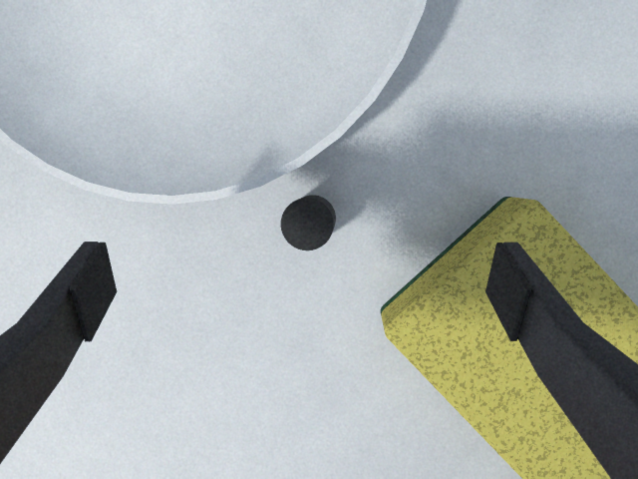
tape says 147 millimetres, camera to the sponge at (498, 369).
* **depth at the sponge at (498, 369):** 147 millimetres
